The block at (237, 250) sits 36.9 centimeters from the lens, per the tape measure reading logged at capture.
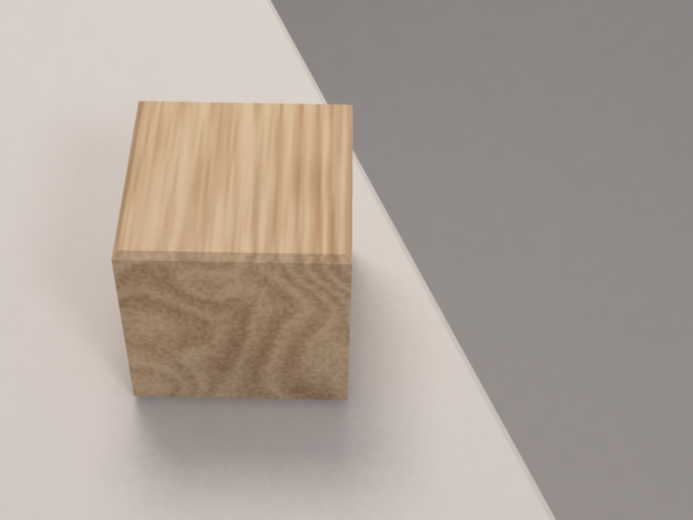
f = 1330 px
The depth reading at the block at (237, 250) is 36.9 centimeters.
